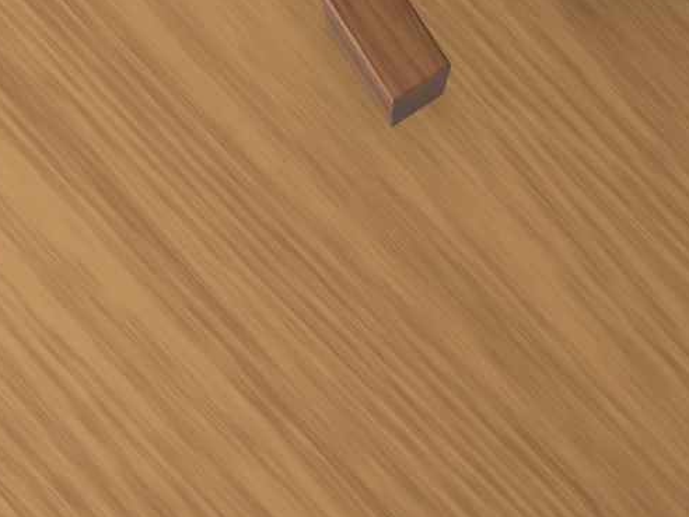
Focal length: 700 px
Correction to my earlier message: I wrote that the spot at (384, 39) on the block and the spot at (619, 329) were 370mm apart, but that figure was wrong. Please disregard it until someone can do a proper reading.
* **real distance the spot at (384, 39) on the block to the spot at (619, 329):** 164mm
